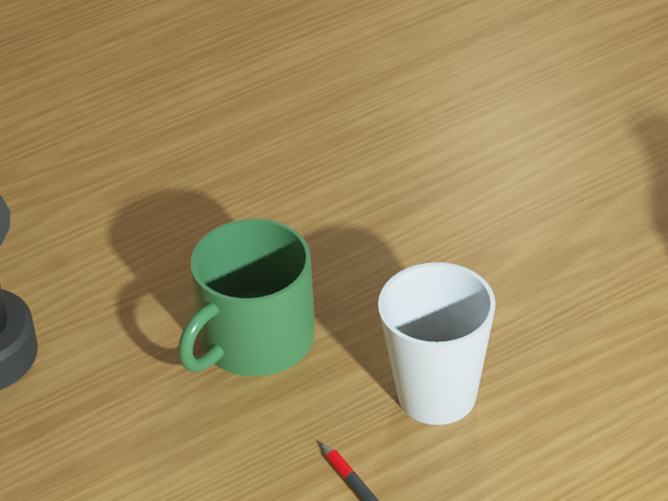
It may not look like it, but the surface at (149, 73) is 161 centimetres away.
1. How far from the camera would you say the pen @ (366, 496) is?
126 centimetres.
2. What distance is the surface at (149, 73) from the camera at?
161 centimetres.
